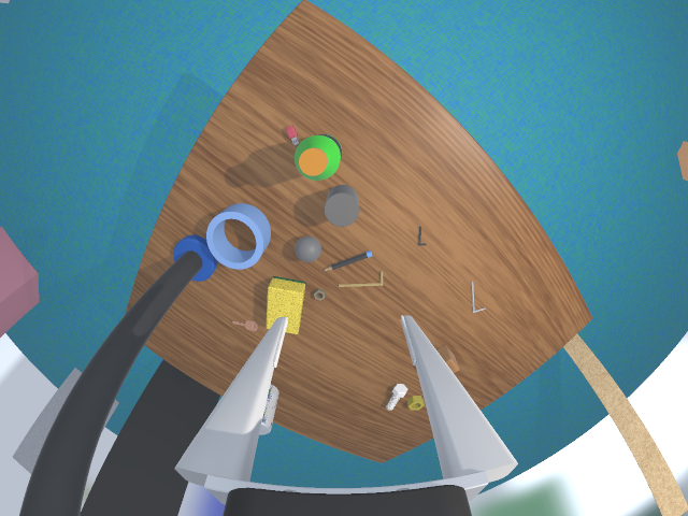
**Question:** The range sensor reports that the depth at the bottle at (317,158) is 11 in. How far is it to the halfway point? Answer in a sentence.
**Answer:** Going by the figure you gave, it's 5.5 in.

